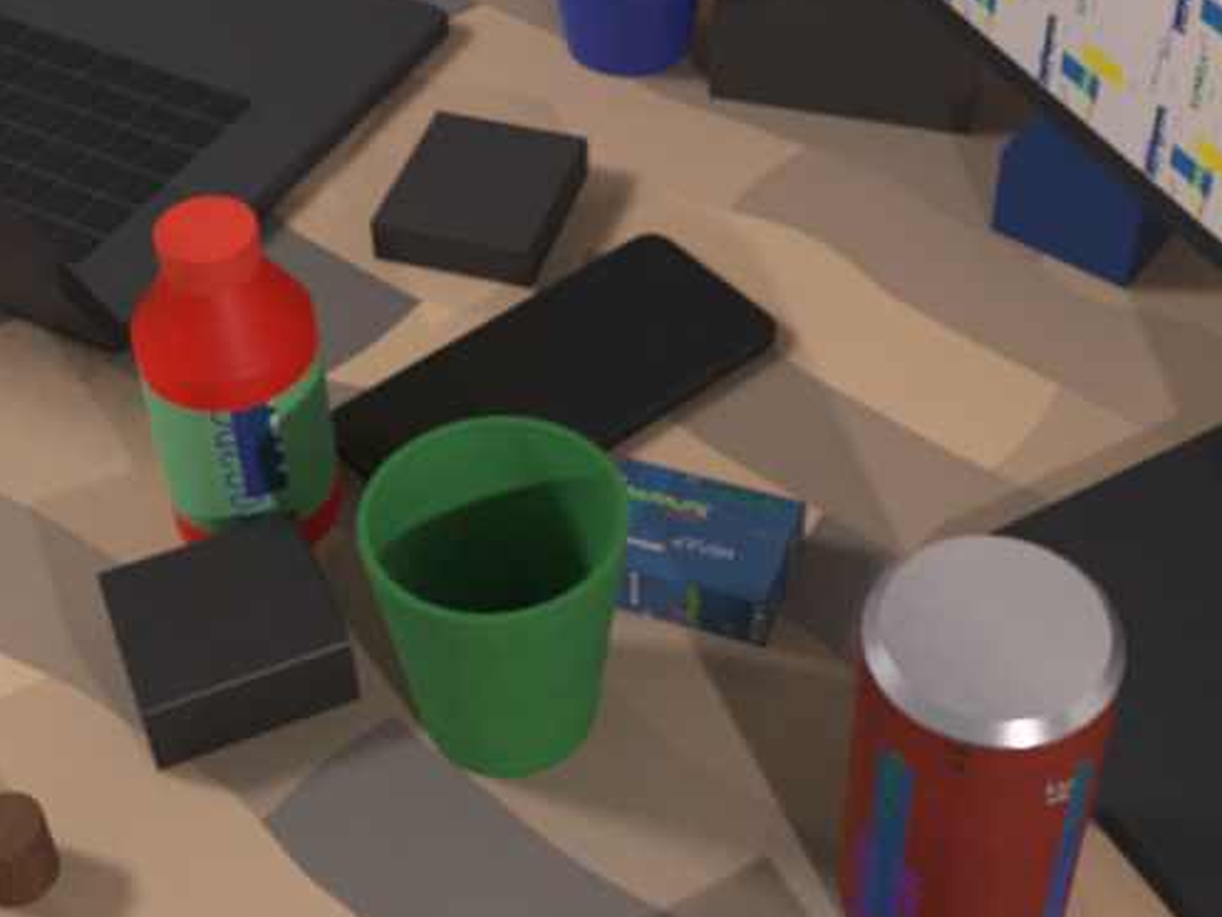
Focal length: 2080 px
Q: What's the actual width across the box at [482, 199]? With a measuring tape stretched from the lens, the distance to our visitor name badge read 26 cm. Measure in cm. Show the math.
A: Depth ≈ 79.8 cm
Edge pixels: (396, 181), (566, 215)
Apparent size = √((566 - 396)² + (215 - 181)²) = 173 px
Real size = depth × apparent size / focal length = 79.8 × 173 / 2080 = 6.6 cm
